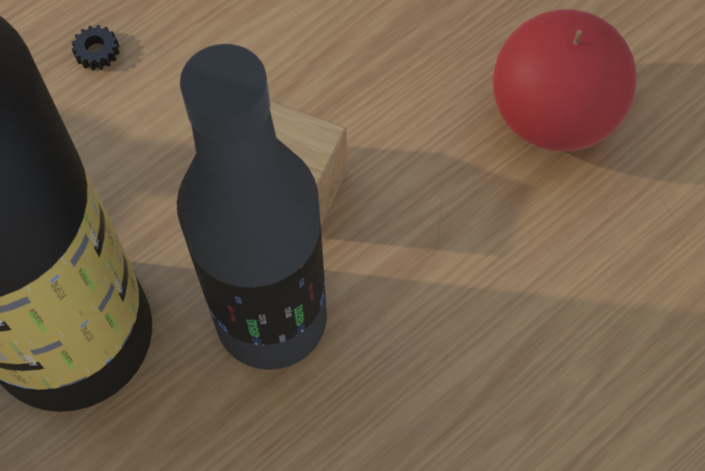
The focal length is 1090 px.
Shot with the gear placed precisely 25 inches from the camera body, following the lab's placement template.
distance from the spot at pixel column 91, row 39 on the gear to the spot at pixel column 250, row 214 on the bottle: 11 inches.
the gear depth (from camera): 25 inches.
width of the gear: 1 inch.
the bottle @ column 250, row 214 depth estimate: 16 inches.
